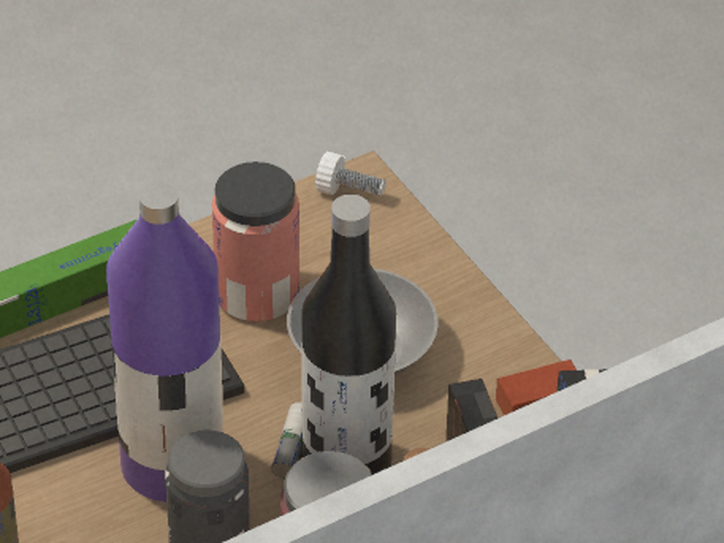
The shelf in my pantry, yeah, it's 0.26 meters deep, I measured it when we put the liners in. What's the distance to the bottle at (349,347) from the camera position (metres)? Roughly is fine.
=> 2.2 meters, roughly.
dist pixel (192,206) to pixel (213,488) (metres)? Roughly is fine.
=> About 1.5 meters, straight-line.
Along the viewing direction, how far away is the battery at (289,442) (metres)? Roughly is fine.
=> The camera is 2.3 meters from the battery at (289,442).
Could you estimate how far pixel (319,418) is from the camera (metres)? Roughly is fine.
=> About 2.3 meters from the camera.
